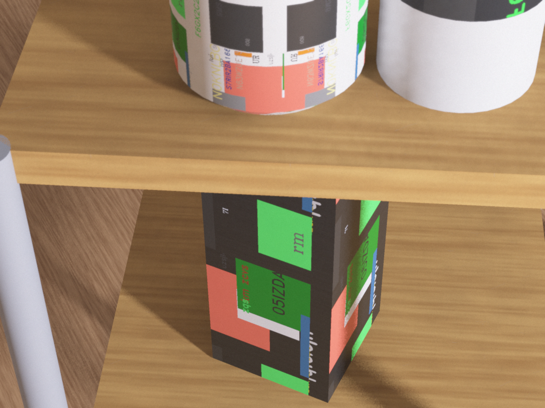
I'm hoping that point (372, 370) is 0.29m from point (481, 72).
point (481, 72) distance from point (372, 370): 0.26m
